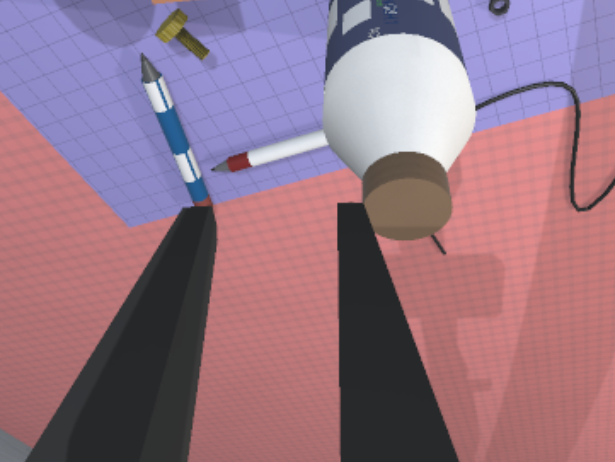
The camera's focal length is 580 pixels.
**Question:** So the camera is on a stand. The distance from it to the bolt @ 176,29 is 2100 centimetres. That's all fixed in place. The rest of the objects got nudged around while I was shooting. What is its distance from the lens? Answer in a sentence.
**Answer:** It looks closer to 29.8 centimetres, so I'd double-check that 2100 centimetres.

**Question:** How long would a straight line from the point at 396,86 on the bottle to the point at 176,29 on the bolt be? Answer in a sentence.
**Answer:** The distance is about 15.2 centimetres.

